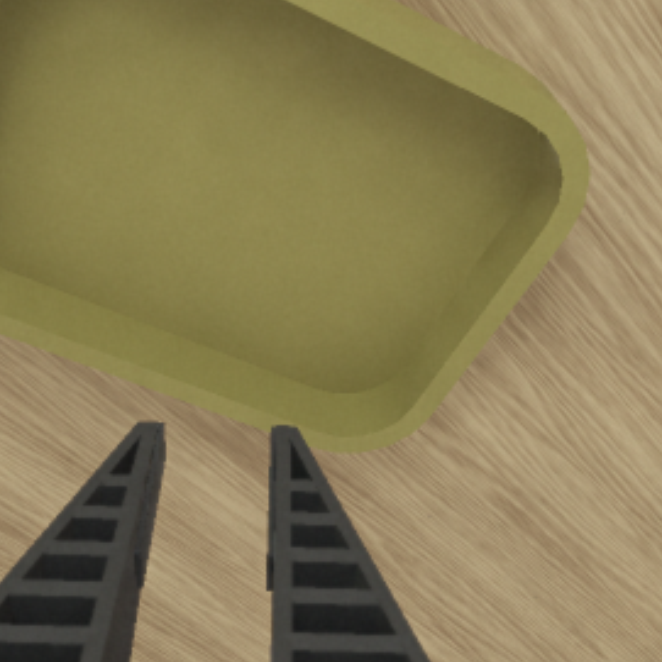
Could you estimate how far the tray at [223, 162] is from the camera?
The depth is 26.2 cm.
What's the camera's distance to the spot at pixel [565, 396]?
The spot at pixel [565, 396] sits about 32.7 cm away.
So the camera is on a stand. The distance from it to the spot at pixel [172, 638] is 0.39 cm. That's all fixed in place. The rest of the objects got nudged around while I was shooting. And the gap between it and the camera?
That 0.39 cm doesn't fit this picture. I'd estimate 40.6 cm.
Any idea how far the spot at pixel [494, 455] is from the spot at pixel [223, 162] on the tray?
Looks like 16.6 cm.
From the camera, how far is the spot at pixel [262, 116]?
Close to 25.4 cm.
